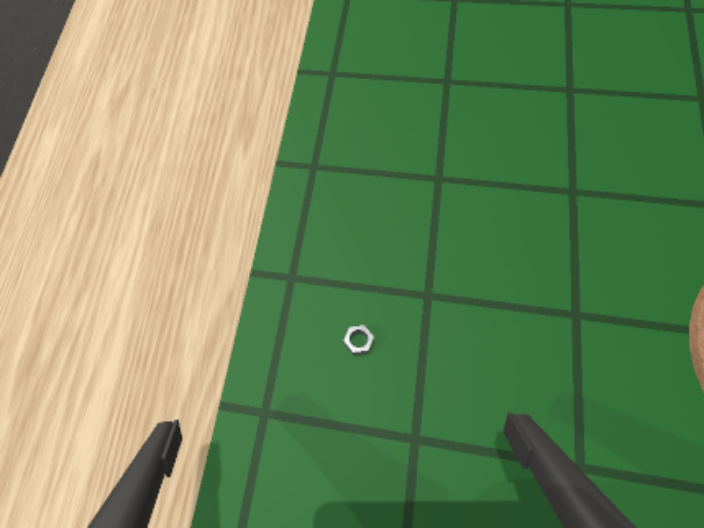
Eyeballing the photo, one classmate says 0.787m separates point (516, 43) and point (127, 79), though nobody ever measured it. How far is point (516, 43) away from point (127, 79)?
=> 0.191m
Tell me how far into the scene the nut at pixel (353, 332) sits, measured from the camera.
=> 0.161m
